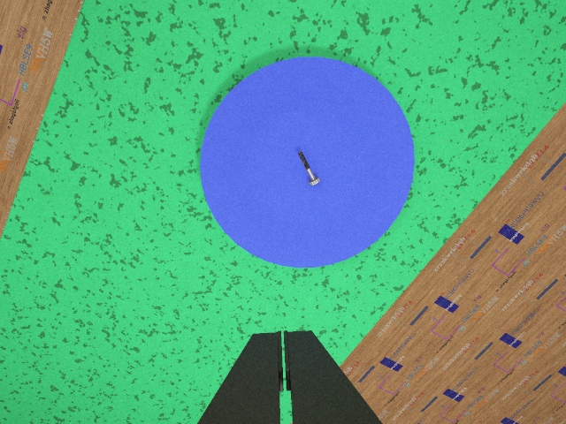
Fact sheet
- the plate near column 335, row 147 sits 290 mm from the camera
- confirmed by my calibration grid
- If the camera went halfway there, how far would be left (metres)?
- It works out to 0.145 metres.
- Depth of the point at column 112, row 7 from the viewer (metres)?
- The camera sees the point at column 112, row 7 at a depth of 0.252 metres.
